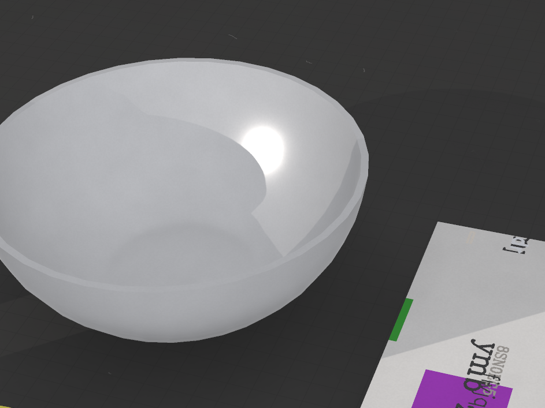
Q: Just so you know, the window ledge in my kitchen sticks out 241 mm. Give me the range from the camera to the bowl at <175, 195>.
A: 607 mm
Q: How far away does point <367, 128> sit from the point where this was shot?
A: 660 mm
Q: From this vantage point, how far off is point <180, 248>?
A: 585 mm
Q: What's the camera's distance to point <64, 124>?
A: 591 mm
